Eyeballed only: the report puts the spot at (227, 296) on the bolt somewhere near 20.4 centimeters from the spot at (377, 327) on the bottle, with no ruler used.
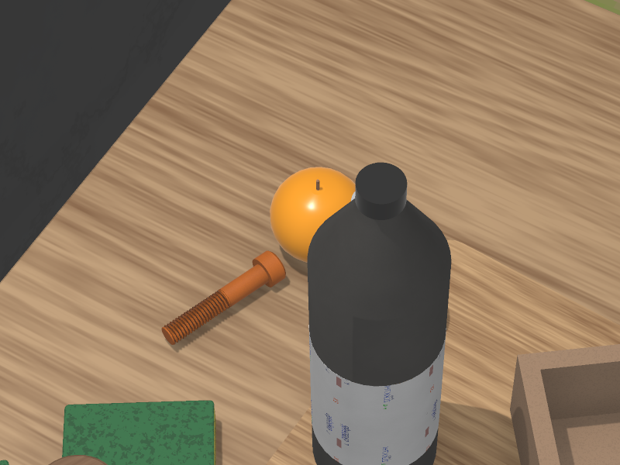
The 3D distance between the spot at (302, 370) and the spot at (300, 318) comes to 4.5 centimeters.
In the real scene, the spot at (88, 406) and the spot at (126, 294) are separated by 11.6 centimeters, point to point.
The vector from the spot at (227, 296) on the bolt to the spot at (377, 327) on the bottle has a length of 28.1 centimeters.
